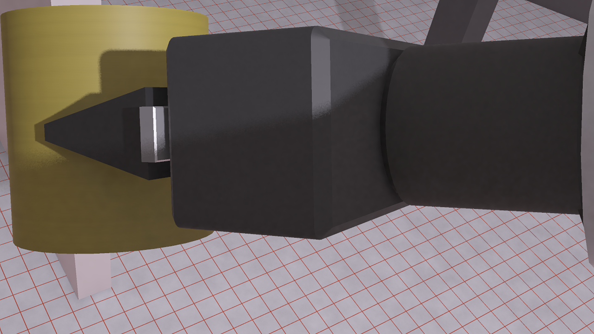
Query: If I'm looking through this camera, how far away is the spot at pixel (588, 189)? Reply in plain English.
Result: The scene depth at the spot at pixel (588, 189) is 0.171 metres.
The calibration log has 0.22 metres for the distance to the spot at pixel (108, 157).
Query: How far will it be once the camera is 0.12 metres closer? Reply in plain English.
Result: Going by the figure you gave, it's 0.1 metres.
